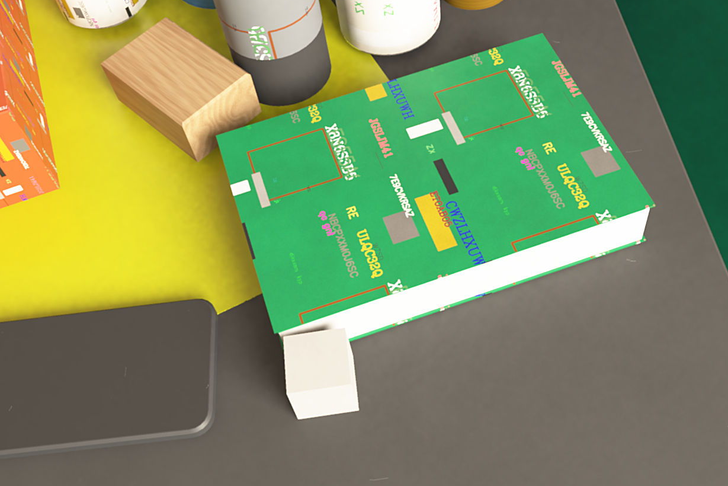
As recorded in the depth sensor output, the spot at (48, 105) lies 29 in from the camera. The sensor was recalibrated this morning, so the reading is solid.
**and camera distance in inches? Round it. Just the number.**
29

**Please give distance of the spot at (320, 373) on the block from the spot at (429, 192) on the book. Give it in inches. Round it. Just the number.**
6

